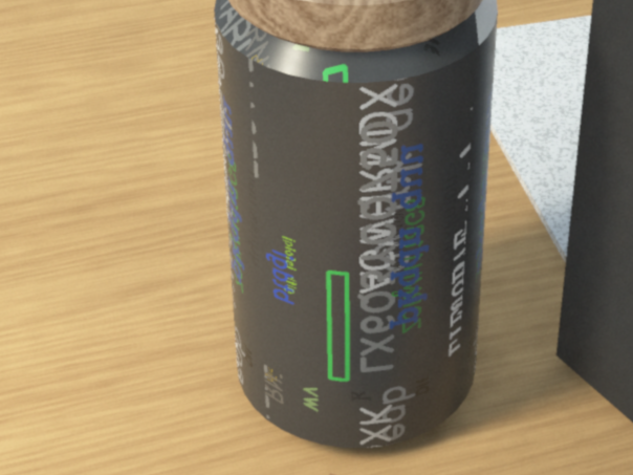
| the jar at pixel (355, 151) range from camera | 14.2in. |
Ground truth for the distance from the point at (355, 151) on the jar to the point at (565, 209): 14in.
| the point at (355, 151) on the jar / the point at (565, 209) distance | 14in. |
